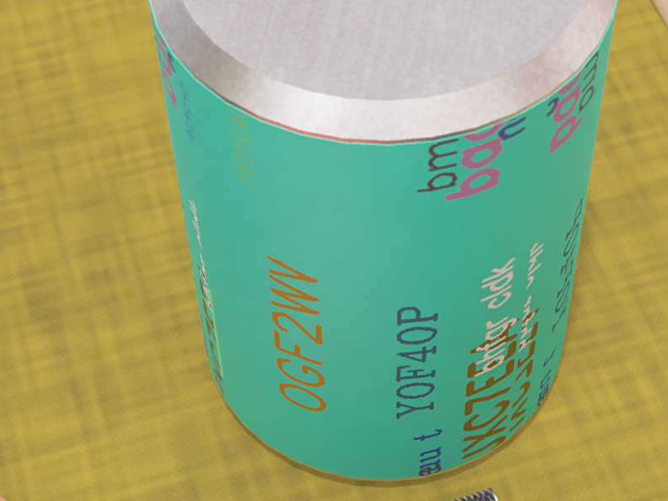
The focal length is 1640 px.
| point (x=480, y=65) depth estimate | 9.4 inches |
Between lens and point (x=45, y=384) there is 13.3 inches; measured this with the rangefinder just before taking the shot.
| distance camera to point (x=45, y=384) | 13.3 inches |
